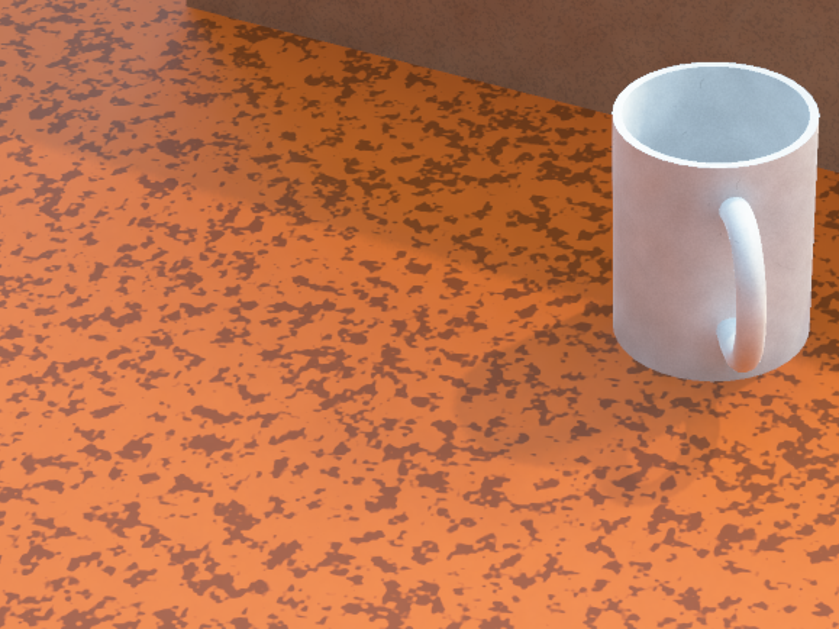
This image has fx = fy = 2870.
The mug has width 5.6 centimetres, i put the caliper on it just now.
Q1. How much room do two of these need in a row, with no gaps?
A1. That would be 11.2 centimetres.

